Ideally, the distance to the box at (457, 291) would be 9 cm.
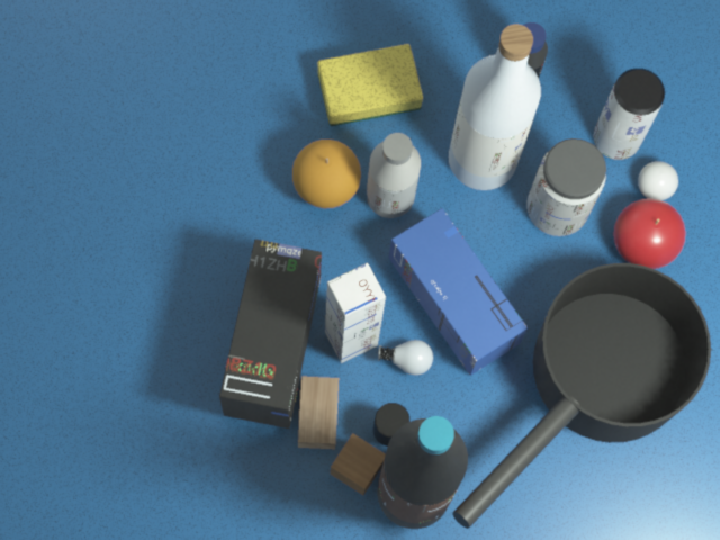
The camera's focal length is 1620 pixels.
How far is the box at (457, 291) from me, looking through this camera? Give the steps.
Real size ≈ 7.7 cm
Endpoints: (427, 311), (486, 270)
Size in pixels = √((486 - 427)² + (311 - 270)²) = 72 px
Distance = focal length · real size / size in pixels = 1620 · 7.7 / 72 = 173.2 cm
